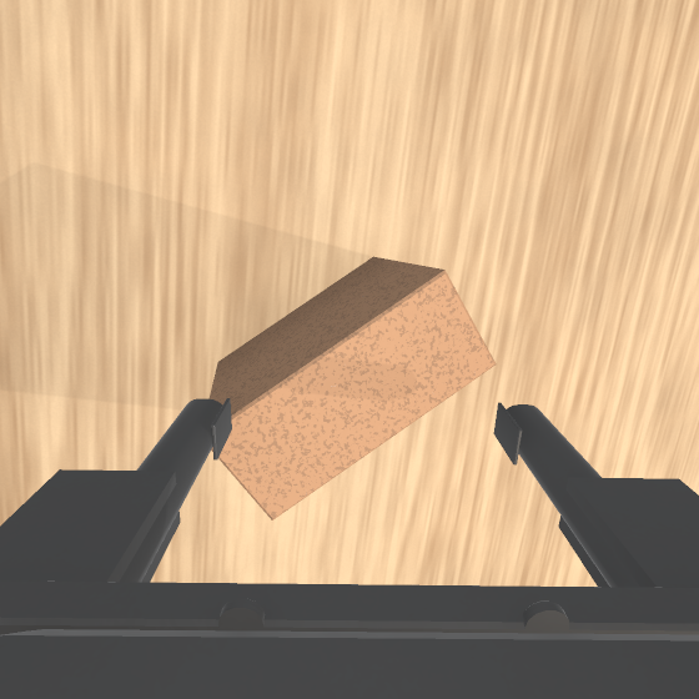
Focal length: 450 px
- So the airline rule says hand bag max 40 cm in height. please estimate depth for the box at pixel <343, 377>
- 12.5 cm
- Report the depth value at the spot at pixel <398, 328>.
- 12.5 cm
